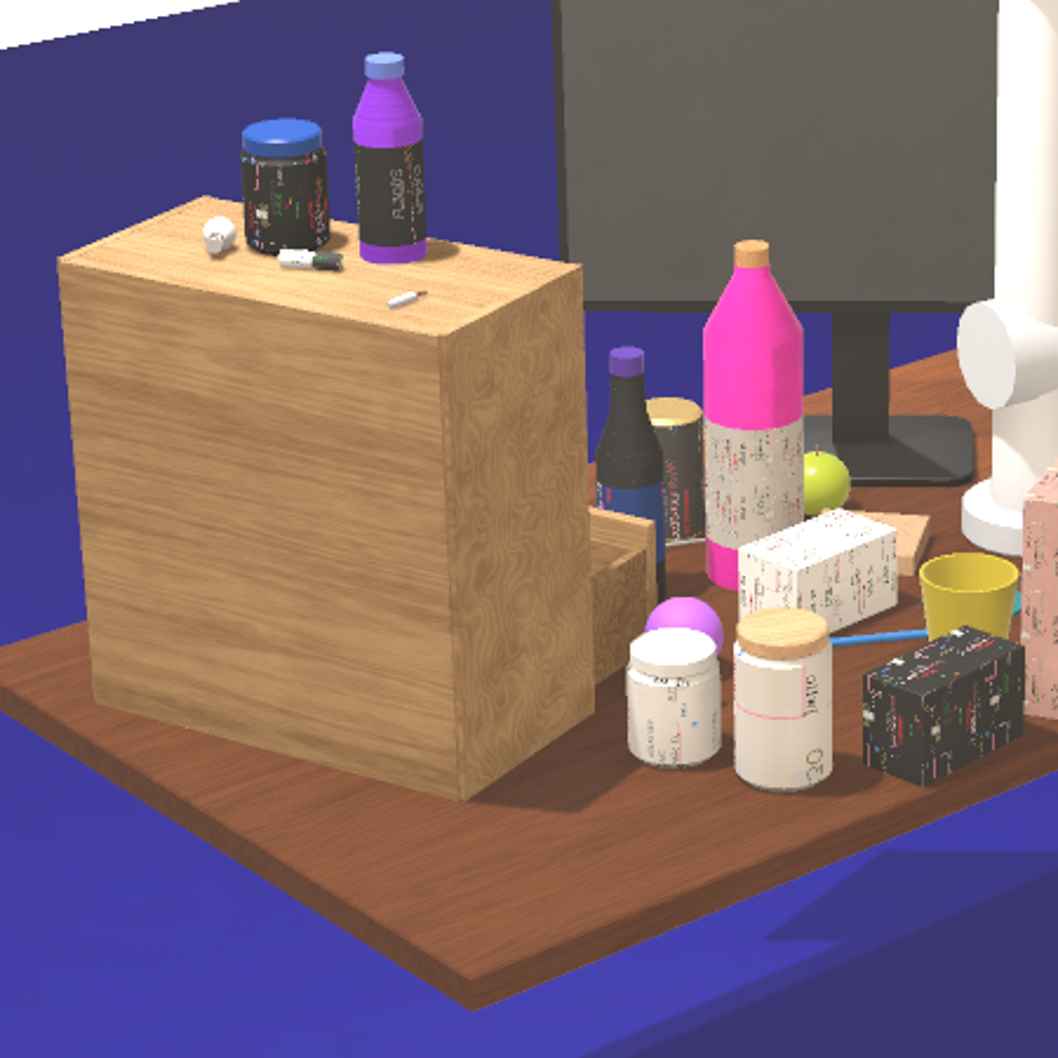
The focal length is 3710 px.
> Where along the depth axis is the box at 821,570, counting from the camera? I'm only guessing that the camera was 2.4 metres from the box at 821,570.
3.2 metres
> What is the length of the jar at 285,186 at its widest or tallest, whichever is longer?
0.1 metres
